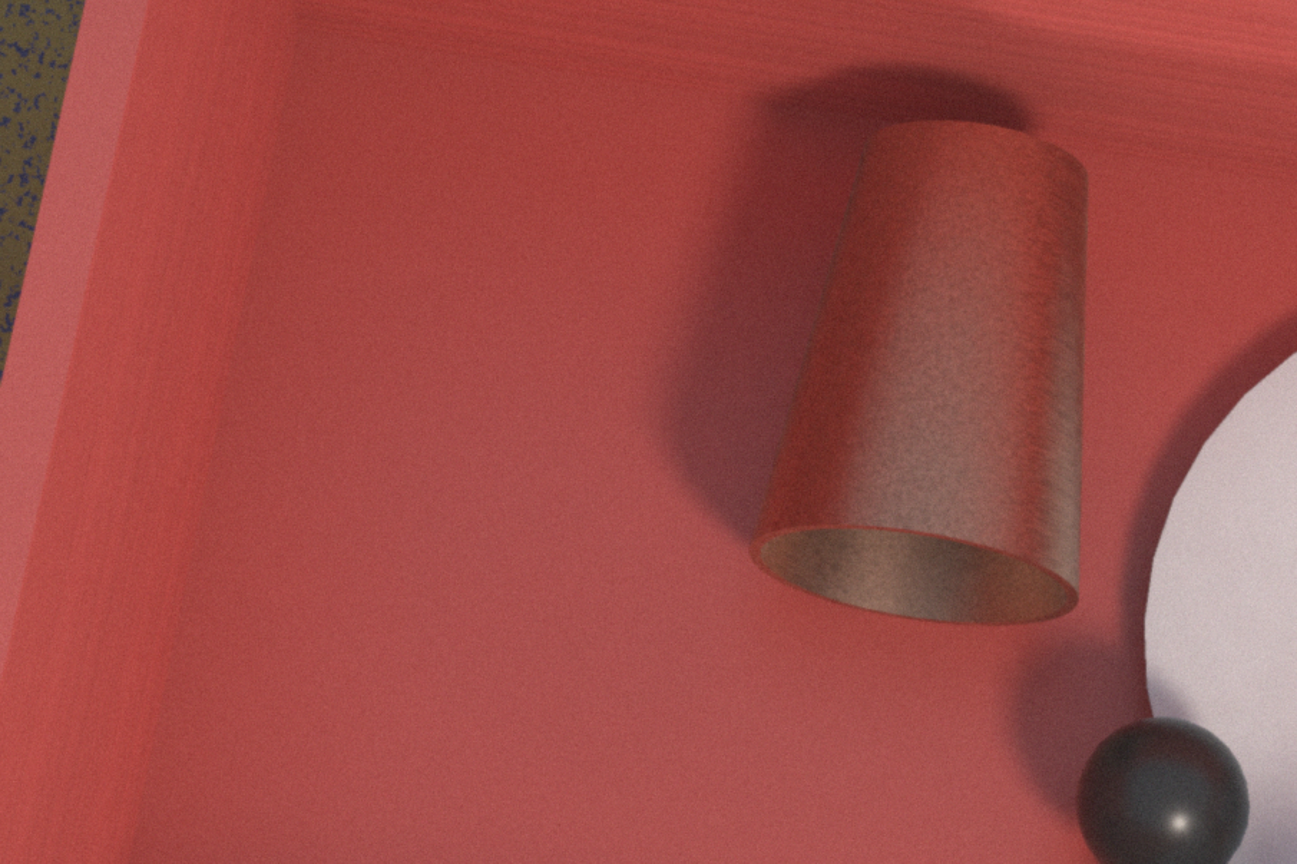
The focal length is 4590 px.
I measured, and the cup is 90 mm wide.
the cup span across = 90 mm
